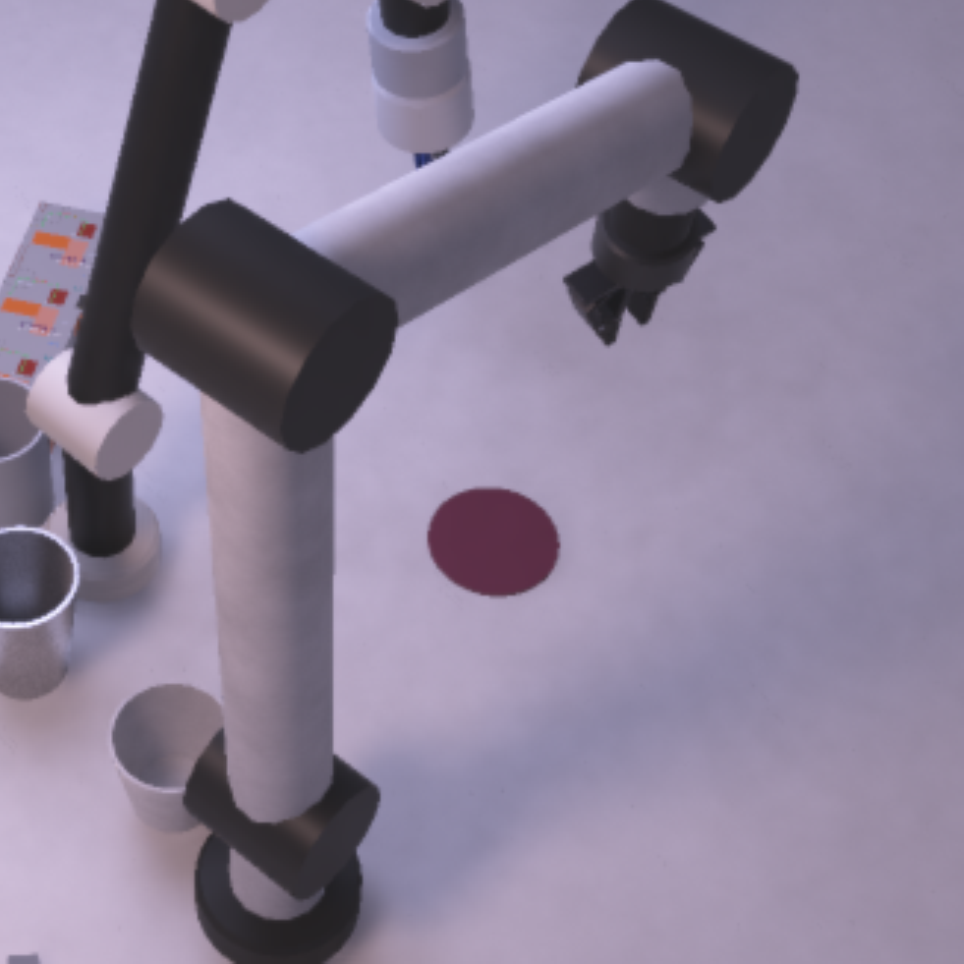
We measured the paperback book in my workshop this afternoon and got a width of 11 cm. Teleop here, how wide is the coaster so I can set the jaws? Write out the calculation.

Depth ≈ 163.8 cm
Edges: (428, 540), (558, 540)
Apparent span = 558 - 428 = 130 px
Focal length ≈ 2130 px
Real span = depth × apparent span / focal length = 163.8 × 130 / 2130 = 10.0 cm
